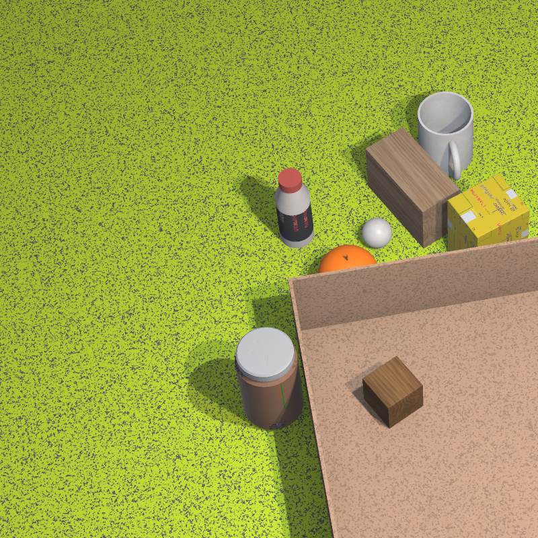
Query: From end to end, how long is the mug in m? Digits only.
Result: 0.11
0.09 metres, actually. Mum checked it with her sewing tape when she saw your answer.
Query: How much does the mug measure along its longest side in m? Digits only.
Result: 0.09
